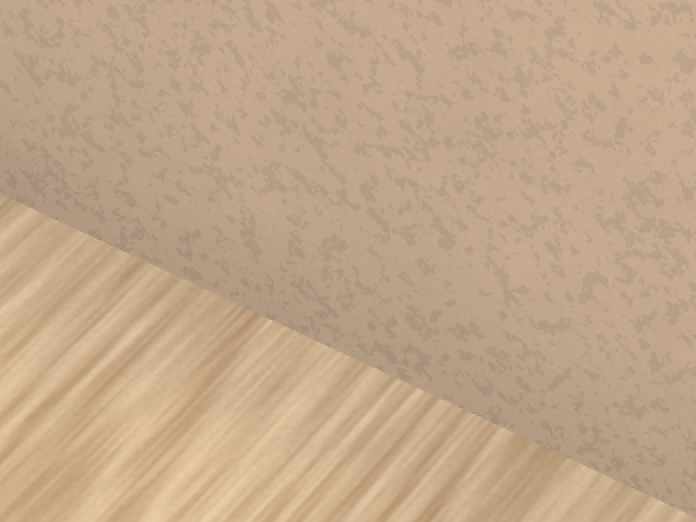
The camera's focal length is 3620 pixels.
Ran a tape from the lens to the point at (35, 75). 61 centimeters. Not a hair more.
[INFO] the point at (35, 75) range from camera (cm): 61
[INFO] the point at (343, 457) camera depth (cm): 58.2
